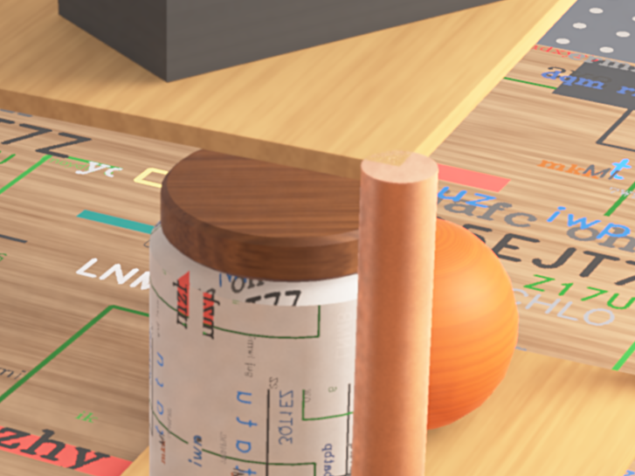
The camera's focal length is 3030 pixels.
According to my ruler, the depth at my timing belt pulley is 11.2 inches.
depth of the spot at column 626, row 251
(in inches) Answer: 48.9
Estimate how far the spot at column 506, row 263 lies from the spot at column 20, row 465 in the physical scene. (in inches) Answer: 9.8
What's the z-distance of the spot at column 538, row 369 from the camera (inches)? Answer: 44.8
